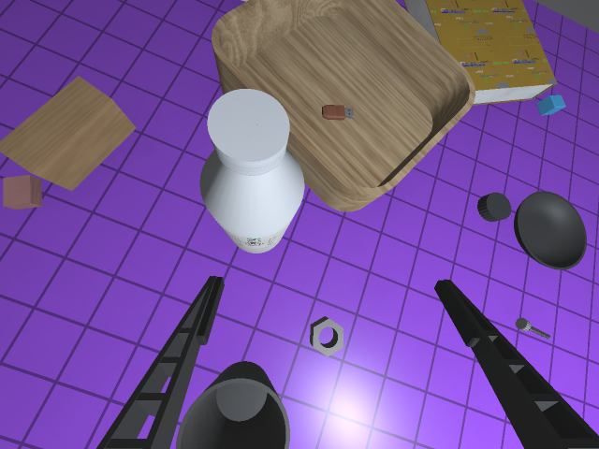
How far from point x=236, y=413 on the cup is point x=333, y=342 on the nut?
Roughly 4.6 inches in a straight line.
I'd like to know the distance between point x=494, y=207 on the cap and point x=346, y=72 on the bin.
Approximately 10.4 inches.
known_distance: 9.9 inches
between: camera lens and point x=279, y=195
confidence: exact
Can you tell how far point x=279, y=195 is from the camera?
That's 9.9 inches.
